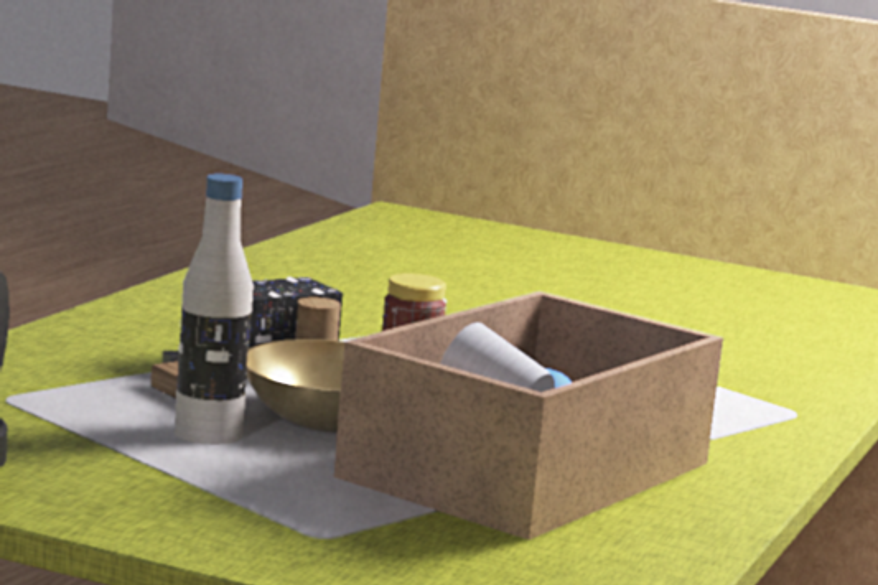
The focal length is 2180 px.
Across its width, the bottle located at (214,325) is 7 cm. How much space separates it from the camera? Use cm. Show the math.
Actual size ≈ 7.0 cm (from the question)
Edge pixels: (181, 307), (249, 311)
Apparent size = √((249 - 181)² + (311 - 307)²) = 68 px
Distance = focal length · actual size / apparent size = 2180 · 7.0 / 68 = 224.4 cm
